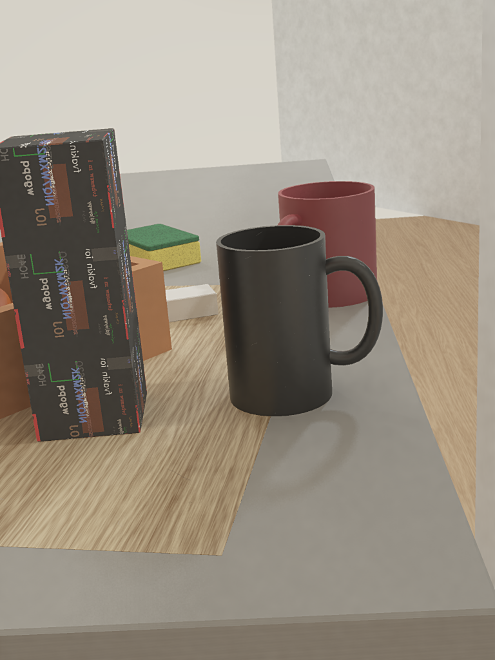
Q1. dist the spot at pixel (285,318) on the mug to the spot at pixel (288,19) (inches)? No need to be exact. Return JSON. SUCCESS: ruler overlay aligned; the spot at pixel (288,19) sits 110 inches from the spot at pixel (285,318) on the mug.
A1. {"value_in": 110}

